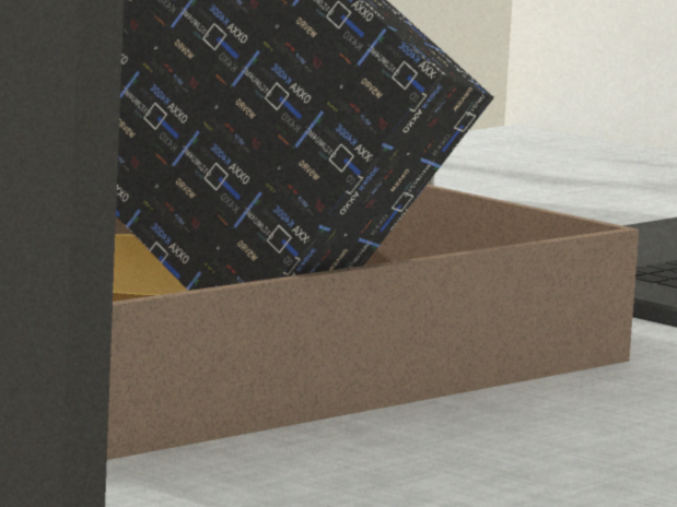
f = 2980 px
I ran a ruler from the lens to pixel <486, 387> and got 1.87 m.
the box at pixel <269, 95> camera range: 1.77 m.
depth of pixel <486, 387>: 1.87 m.
